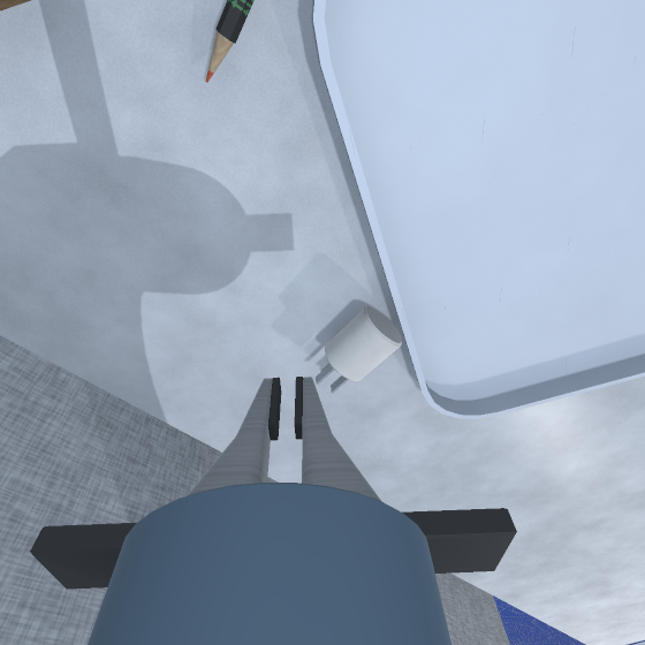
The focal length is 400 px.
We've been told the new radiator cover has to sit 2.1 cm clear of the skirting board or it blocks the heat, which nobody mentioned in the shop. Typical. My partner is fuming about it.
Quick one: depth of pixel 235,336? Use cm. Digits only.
25.1
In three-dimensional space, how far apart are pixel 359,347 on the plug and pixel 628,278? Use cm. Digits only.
16.8
